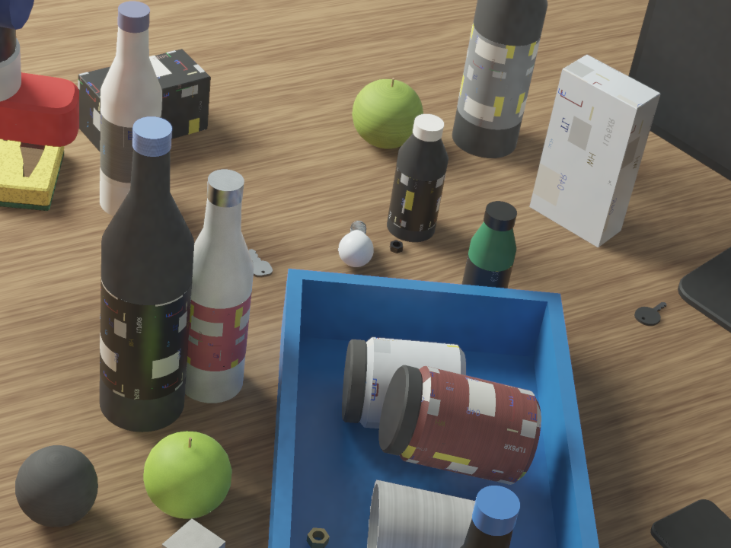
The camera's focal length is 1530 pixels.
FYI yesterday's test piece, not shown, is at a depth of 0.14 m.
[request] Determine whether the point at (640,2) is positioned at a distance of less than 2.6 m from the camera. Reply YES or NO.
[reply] YES.
